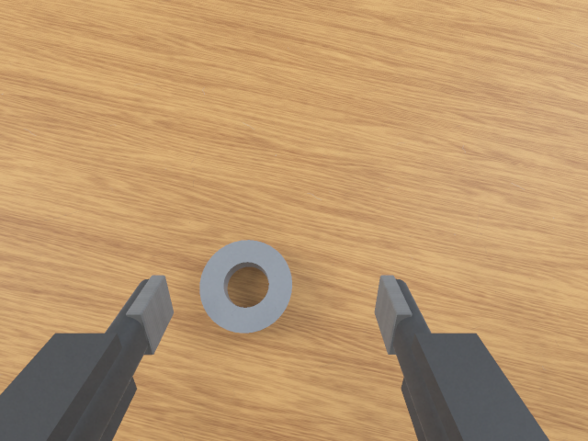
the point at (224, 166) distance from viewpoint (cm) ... 26.6
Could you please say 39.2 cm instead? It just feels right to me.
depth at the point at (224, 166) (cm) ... 26.6
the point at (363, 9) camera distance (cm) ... 34.1
